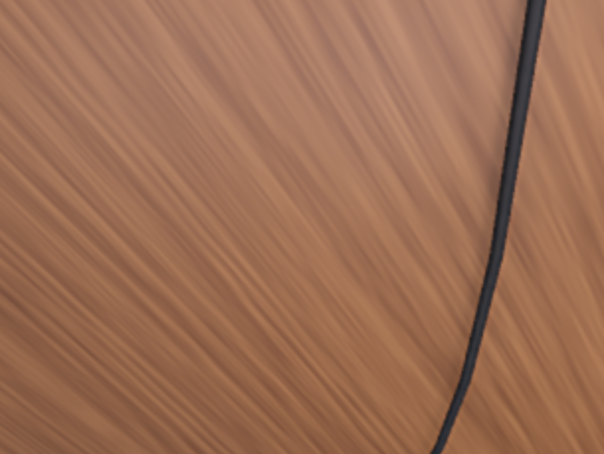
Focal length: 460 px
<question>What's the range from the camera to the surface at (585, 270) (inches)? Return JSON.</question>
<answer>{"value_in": 7.5}</answer>
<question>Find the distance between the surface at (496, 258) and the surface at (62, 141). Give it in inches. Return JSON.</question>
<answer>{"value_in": 7.6}</answer>
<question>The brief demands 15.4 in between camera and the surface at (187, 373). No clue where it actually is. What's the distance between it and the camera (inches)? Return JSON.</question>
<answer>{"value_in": 10.8}</answer>
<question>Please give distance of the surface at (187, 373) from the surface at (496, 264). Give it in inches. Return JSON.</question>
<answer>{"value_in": 7.4}</answer>
